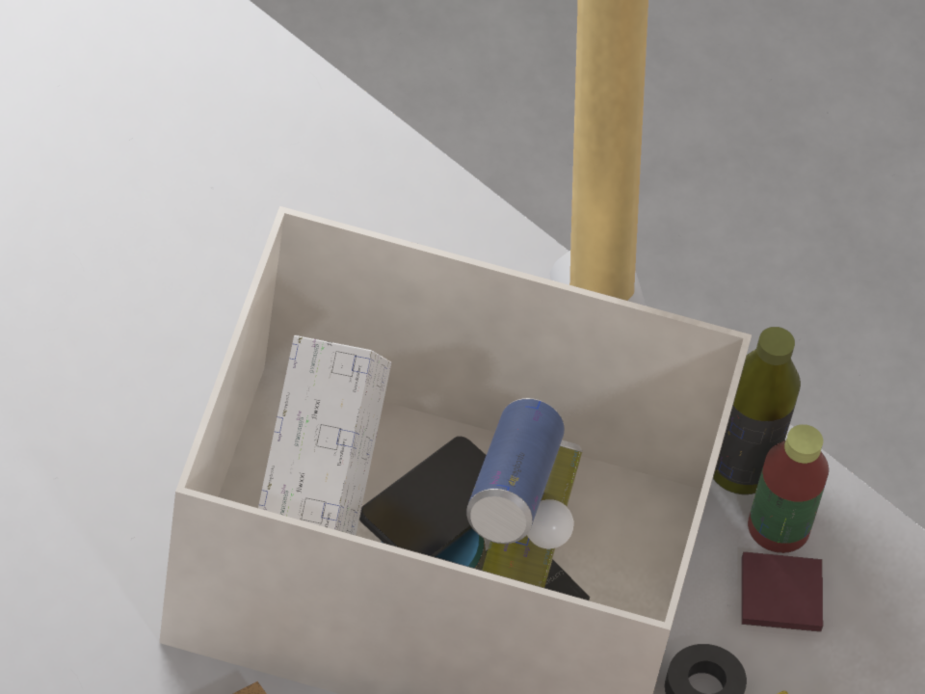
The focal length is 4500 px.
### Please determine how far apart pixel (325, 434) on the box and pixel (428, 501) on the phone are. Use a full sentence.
The straight-line distance between pixel (325, 434) on the box and pixel (428, 501) on the phone is 0.15 m.

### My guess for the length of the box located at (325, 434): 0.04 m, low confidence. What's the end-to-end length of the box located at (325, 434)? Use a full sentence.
Along its longest axis, the box located at (325, 434) measures 0.14 m.

